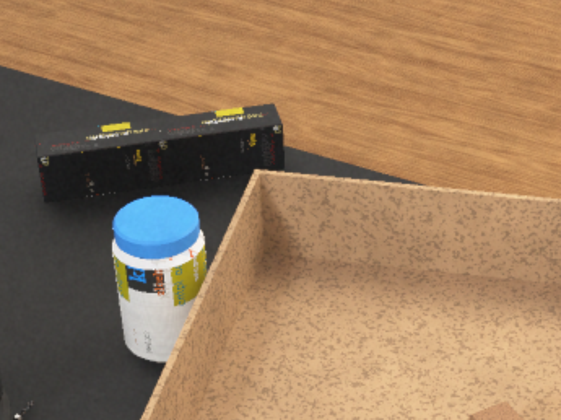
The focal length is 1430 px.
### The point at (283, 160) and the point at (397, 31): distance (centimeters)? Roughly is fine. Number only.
202

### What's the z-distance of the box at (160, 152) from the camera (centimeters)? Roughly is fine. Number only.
116

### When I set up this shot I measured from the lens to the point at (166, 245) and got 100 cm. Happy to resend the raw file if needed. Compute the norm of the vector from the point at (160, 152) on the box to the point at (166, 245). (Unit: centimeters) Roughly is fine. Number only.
25

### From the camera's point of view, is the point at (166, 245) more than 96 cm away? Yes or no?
yes

